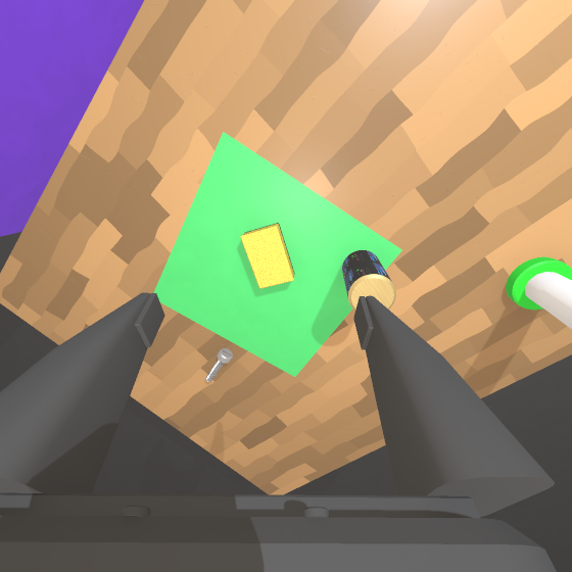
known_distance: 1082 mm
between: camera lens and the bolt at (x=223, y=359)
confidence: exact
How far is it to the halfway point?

It works out to 541 mm.

